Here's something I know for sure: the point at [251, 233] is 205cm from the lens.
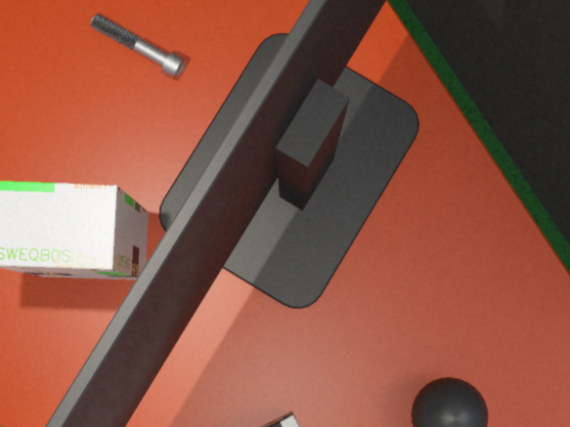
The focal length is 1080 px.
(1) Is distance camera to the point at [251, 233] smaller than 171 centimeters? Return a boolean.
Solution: False
